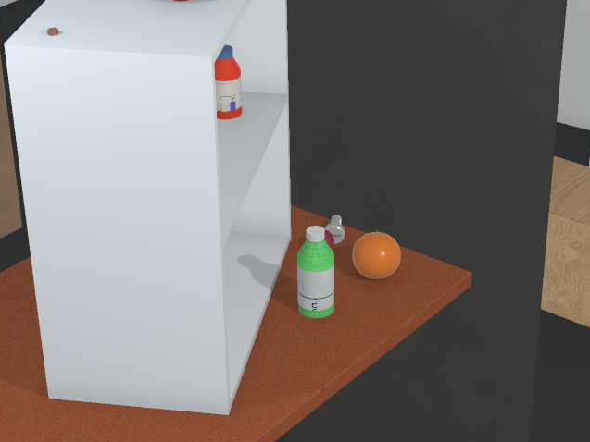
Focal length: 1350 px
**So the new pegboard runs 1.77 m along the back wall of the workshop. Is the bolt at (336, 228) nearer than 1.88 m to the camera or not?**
No

